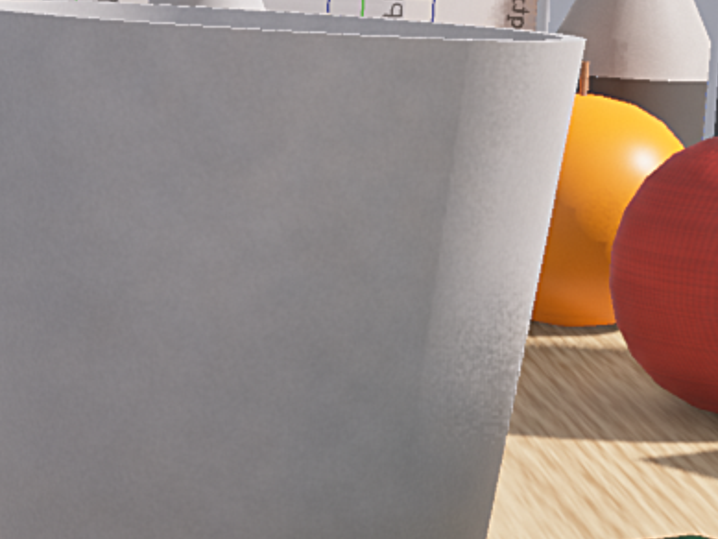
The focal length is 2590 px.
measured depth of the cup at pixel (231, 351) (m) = 0.31
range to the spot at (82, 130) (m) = 0.31
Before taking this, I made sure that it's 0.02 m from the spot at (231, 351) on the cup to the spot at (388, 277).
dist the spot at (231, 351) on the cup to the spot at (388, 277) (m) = 0.02
